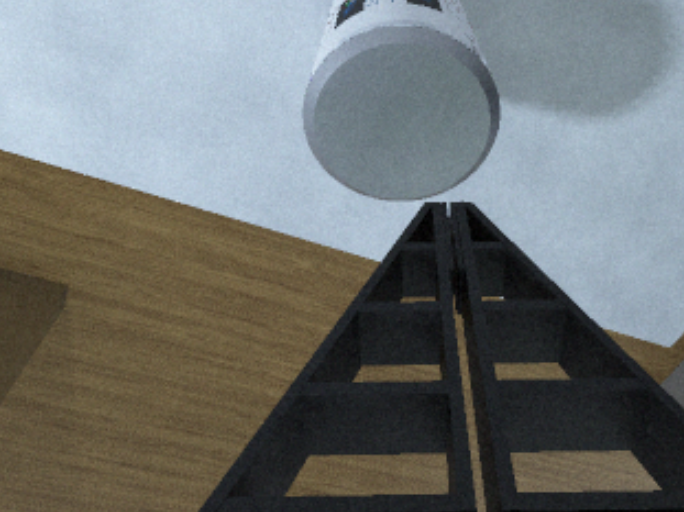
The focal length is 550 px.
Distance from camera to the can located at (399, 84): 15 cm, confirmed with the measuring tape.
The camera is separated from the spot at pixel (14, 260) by 150 cm.
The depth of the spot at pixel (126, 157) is 31 cm.
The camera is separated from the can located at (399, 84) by 15 cm.
